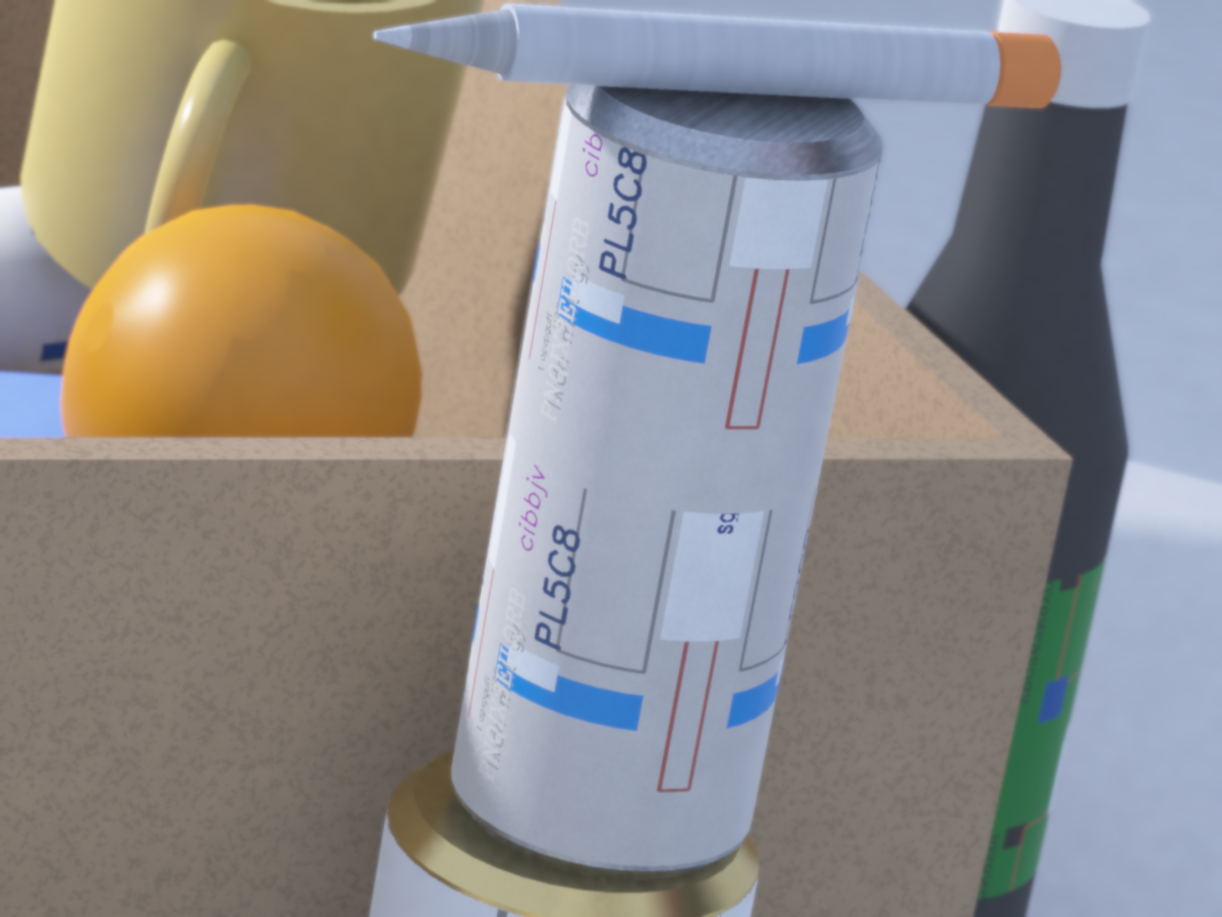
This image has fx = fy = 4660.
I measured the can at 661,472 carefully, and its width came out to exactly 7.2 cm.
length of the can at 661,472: 18.6 cm
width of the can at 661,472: 7.2 cm
